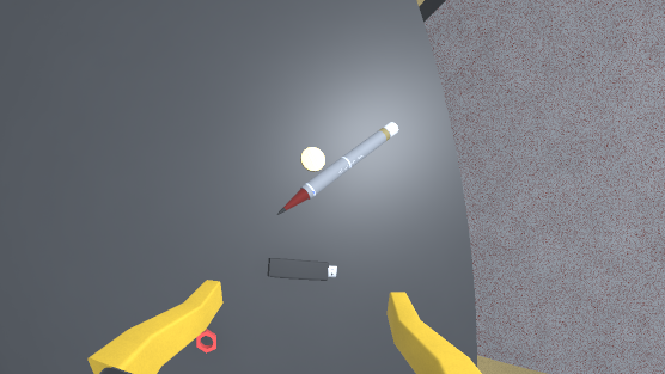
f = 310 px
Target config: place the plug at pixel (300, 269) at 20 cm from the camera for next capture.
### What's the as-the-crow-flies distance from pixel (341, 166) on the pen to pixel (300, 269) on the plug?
It's about 7.7 cm.

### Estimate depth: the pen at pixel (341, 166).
Somewhere near 22 cm.

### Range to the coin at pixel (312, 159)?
That's 22.2 cm.

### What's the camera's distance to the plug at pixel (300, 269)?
I'd estimate 19.8 cm.

